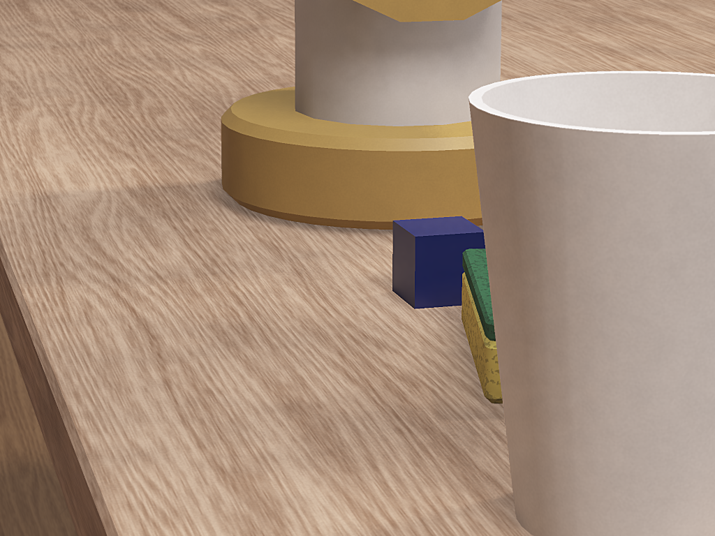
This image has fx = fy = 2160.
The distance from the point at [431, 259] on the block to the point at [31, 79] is 20.2 inches.
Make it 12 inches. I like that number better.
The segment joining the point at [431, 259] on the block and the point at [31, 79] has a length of 20.2 inches.
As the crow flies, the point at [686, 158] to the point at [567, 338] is 2 inches.
